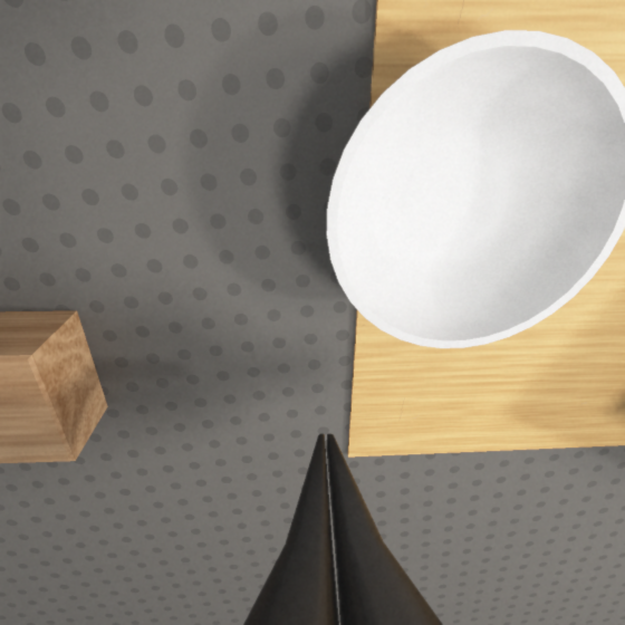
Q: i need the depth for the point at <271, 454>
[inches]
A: 7.9in
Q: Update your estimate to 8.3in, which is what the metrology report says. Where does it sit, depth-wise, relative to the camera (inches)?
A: 8.3in
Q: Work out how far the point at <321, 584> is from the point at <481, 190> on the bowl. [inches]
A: 5.3in
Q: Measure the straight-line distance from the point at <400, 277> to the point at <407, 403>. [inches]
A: 3in
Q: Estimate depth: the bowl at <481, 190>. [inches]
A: 5.5in
